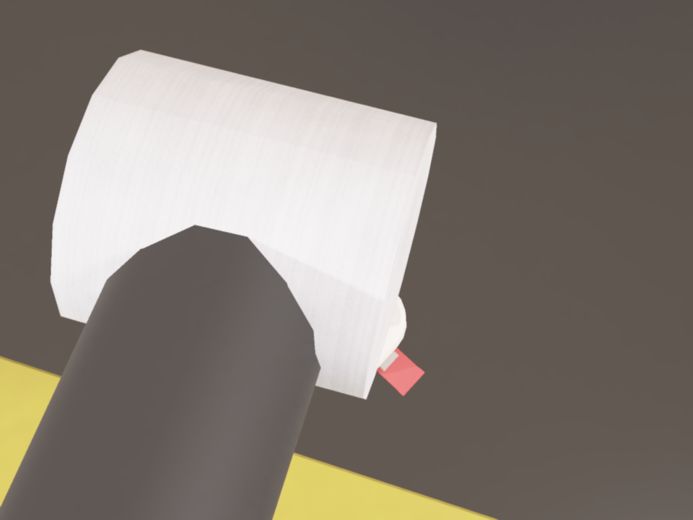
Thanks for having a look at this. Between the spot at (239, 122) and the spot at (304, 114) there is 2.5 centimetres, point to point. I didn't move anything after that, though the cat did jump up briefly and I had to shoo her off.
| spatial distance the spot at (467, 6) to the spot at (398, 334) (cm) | 180.4 |
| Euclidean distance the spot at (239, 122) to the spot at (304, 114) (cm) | 2.5 |
